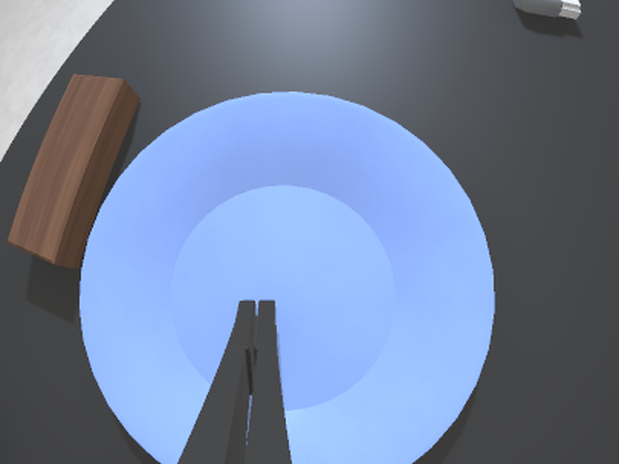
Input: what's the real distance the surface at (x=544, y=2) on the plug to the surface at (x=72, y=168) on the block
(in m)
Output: About 0.244 m.
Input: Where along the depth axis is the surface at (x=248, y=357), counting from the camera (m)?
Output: About 0.107 m.
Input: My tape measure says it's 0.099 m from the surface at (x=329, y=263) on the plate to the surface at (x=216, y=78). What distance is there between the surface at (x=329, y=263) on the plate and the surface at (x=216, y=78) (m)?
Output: 0.099 m.
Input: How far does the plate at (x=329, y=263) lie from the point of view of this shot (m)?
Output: About 0.146 m.
